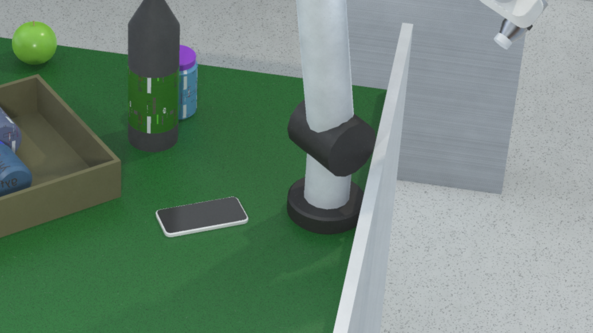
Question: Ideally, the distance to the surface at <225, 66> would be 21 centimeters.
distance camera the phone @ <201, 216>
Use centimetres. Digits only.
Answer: 298

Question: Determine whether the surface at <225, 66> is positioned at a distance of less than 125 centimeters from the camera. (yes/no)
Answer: no

